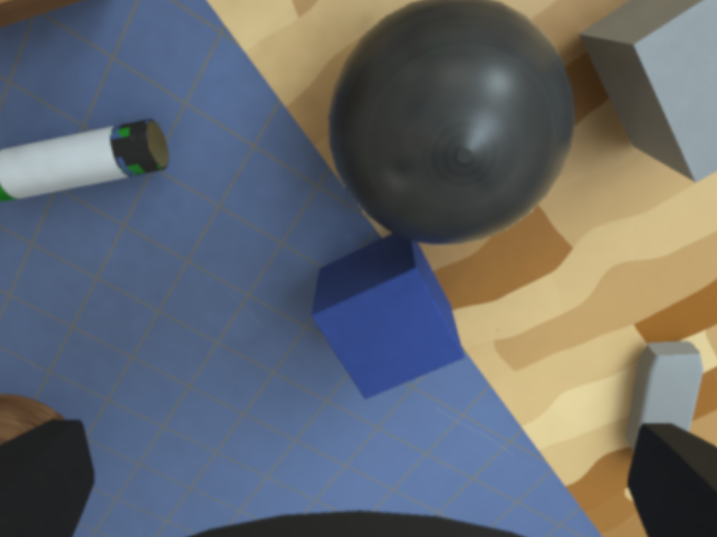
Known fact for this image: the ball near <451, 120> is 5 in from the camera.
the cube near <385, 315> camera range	7 in.
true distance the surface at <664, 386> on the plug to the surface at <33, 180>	9 in.
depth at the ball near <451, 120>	5 in.
